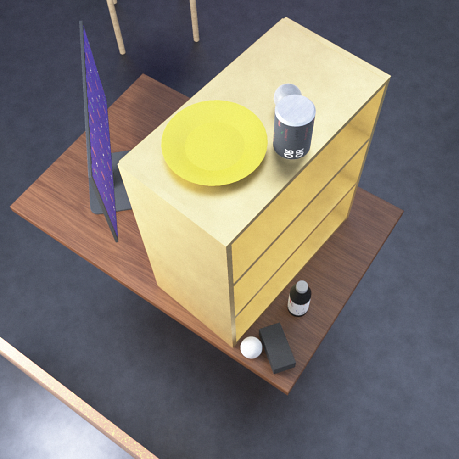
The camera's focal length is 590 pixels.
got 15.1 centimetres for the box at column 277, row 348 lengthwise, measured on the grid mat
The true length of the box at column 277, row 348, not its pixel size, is 15.1 centimetres.
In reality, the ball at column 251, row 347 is 6.8 centimetres wide.
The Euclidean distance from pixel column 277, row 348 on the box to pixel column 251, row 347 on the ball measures 8.4 centimetres.
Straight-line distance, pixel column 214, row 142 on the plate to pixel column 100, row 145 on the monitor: 65.9 centimetres.
